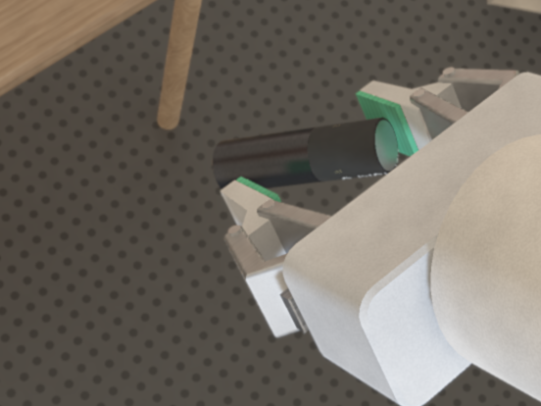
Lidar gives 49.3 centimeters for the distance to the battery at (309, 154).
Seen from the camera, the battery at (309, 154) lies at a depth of 49.3 centimeters.
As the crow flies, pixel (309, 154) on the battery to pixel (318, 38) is 134.3 centimeters.
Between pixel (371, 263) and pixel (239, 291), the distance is 130.2 centimeters.
